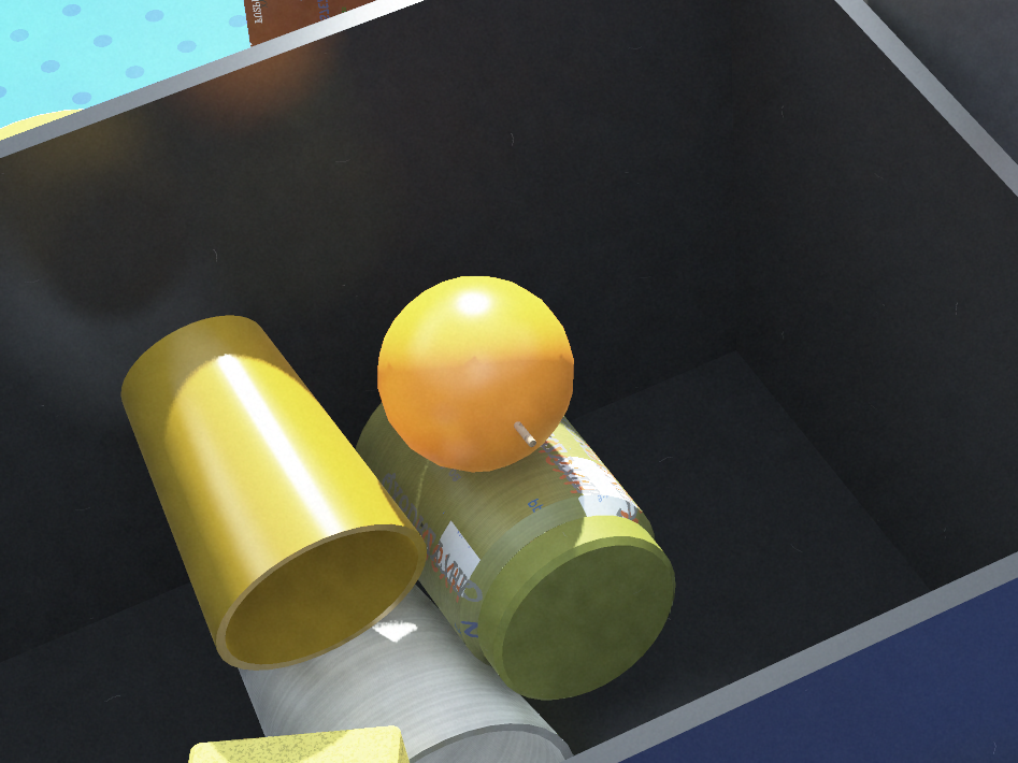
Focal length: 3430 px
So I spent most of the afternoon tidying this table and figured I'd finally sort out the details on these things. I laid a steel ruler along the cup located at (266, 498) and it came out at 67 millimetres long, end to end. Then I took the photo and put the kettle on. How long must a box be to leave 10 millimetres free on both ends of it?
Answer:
That would be 87 millimetres.
